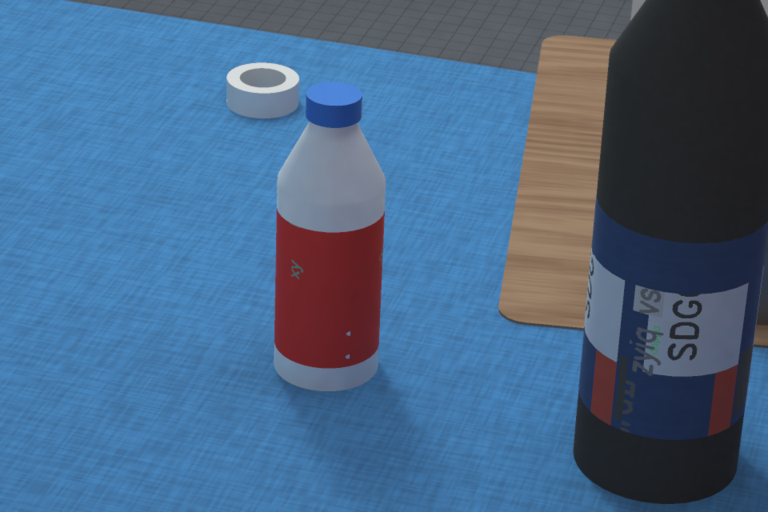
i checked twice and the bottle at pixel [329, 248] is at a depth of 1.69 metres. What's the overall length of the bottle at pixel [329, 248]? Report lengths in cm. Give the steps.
Depth ≈ 169.0 cm (given)
Opposite edges: (326, 391), (333, 82)
Apparent span = √((333 − 326)² + (391 − 82)²) = 309 px
Focal length ≈ 2380 px
Real span = depth × apparent span / focal length = 169.0 × 309 / 2380 = 21.9 cm
